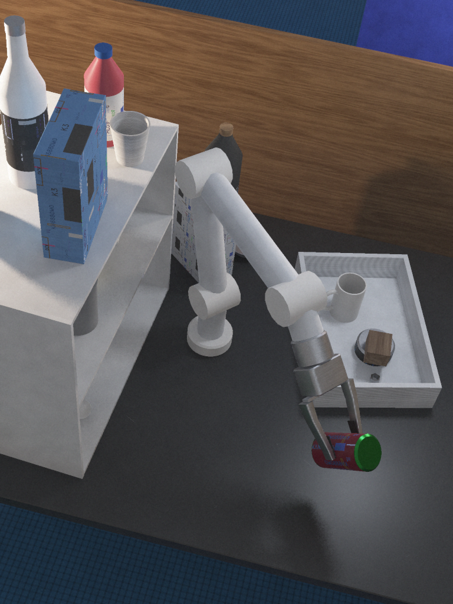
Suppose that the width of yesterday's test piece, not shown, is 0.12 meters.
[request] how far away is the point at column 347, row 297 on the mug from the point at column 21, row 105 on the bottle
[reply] about 0.86 meters
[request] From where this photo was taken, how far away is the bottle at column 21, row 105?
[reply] about 1.35 meters
